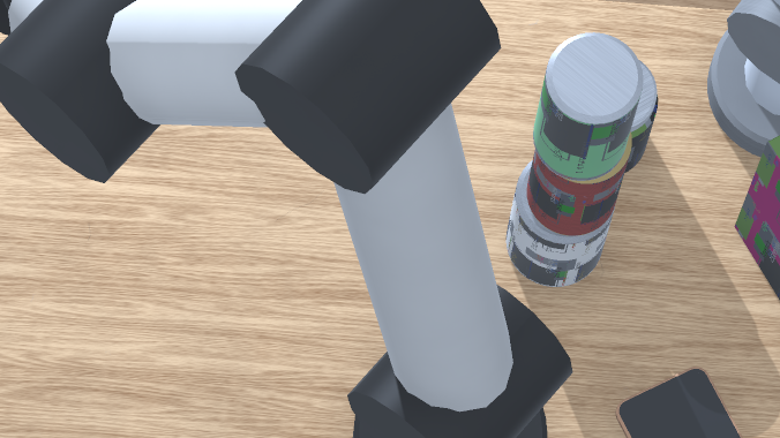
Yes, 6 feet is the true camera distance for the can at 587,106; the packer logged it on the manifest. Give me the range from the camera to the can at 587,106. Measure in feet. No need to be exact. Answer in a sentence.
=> It's 6 feet.
